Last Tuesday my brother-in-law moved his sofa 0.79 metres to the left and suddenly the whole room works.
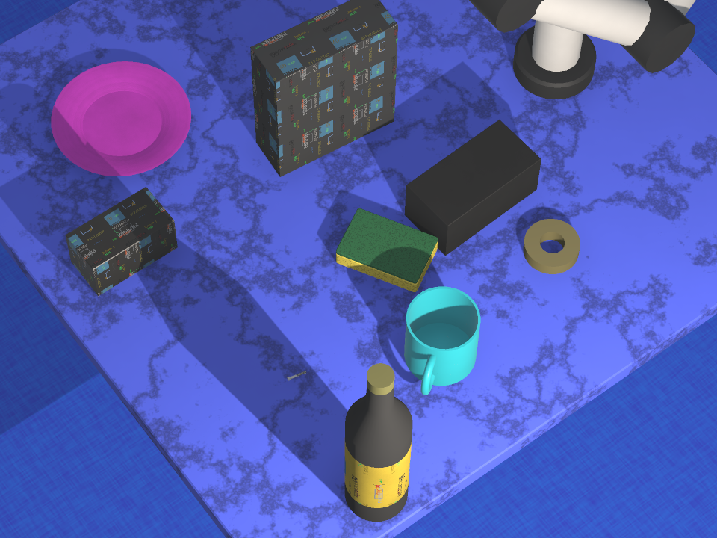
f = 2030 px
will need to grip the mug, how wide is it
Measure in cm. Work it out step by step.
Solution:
Distance ≈ 245.5 cm
Edges: (404, 339), (477, 343)
Span in the image = √((477 - 404)² + (343 - 339)²) = 73 px
Real span = distance · span in the image / focal length = 245.5 · 73 / 2030 = 8.8 cm
